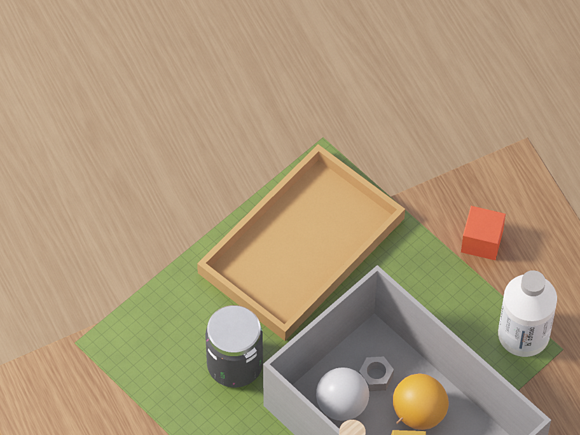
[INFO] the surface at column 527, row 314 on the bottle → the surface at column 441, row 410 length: 0.16 m
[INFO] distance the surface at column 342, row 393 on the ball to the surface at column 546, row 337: 0.29 m
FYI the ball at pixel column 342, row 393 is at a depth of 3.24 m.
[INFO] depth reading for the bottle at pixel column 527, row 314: 3.27 m
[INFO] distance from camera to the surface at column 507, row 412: 3.26 m
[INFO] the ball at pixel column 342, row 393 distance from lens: 3.24 m
